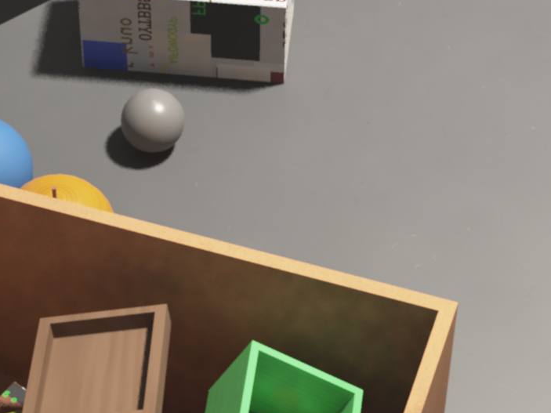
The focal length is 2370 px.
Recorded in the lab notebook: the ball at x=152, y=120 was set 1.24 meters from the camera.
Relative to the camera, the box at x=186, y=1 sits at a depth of 1.25 meters.
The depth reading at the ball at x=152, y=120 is 1.24 meters.
